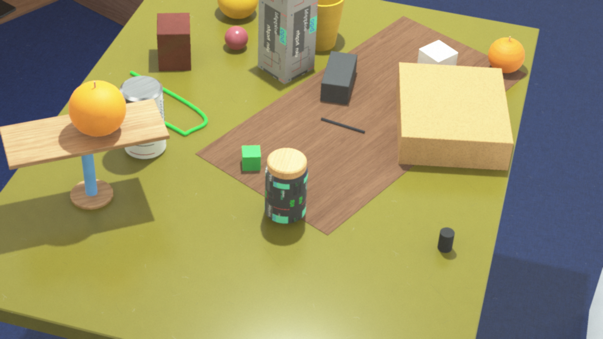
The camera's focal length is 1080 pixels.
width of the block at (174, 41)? Something like 0.06m.
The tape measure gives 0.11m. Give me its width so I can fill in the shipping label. It's 0.11m.
